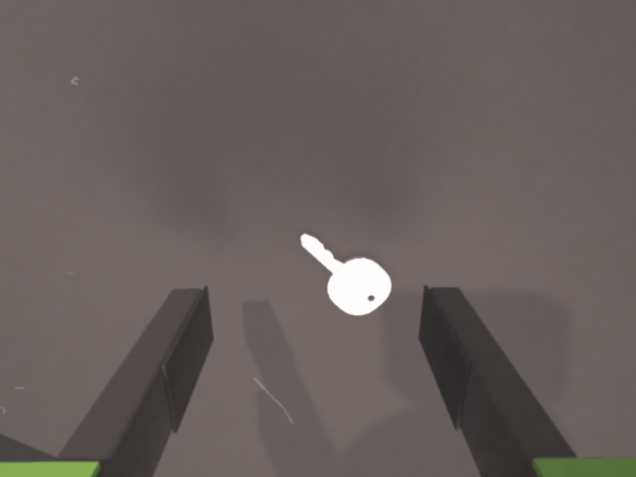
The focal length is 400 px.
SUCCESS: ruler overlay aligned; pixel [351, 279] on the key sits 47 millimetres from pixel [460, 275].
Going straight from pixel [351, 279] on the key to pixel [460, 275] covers 47 millimetres.
